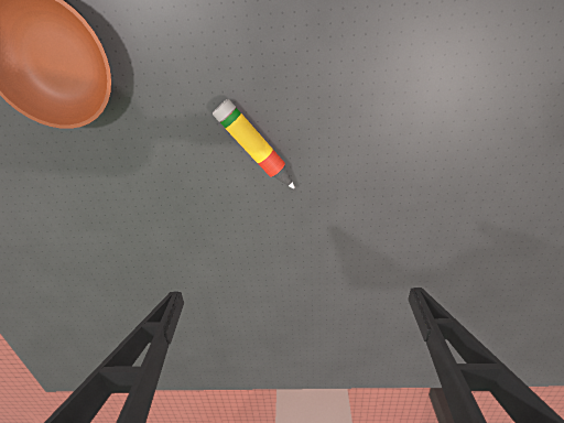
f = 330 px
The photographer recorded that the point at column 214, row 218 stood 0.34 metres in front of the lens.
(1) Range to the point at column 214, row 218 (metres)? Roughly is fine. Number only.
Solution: 0.34
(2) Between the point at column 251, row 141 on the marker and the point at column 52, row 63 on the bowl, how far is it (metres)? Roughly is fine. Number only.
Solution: 0.17
